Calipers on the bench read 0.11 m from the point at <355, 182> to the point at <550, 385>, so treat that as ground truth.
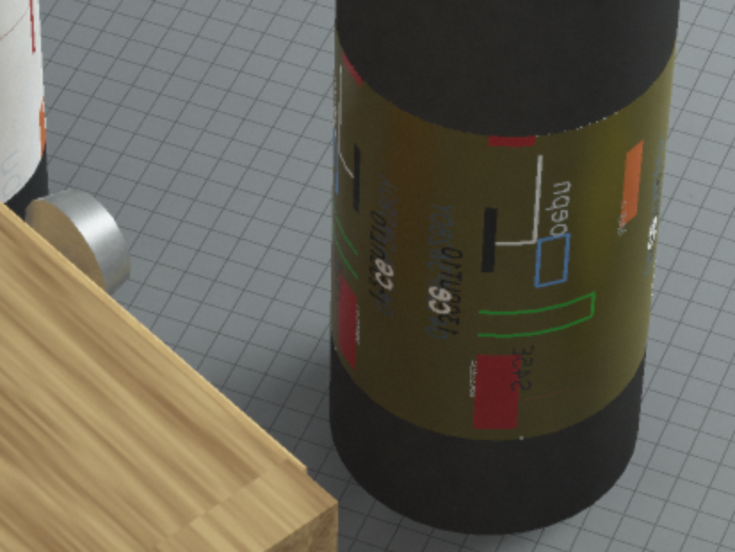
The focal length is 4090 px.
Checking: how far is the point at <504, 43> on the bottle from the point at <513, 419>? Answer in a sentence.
A string stretched from the point at <504, 43> on the bottle to the point at <513, 419> would measure 0.192 m.
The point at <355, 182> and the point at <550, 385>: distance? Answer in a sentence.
The point at <355, 182> and the point at <550, 385> are 0.11 m apart.
